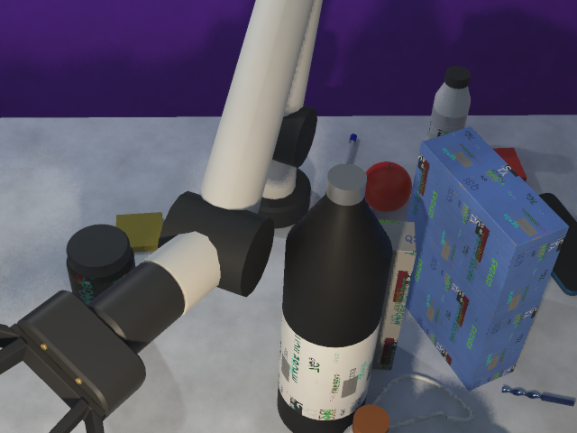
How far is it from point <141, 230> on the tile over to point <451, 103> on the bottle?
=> 409 mm
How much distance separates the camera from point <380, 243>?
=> 689 mm
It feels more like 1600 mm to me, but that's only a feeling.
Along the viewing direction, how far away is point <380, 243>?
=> 689 mm
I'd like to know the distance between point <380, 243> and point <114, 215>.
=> 461 mm
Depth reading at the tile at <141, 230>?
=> 1022 mm
